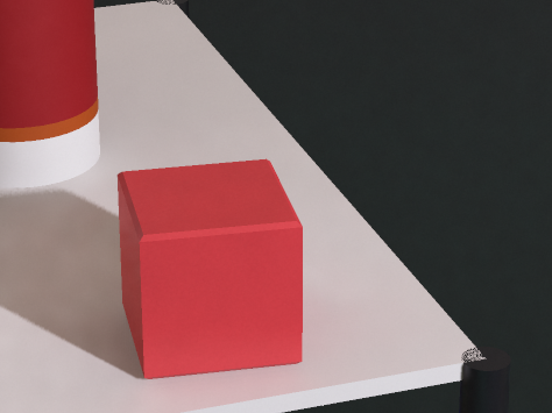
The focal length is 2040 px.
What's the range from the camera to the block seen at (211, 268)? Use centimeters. roughly 49.7 centimeters
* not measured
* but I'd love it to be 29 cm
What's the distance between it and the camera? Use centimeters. roughly 49.7 centimeters
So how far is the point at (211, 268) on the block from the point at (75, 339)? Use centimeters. roughly 5.1 centimeters
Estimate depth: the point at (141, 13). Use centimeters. roughly 74.7 centimeters
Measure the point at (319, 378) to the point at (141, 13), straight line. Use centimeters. roughly 27.1 centimeters
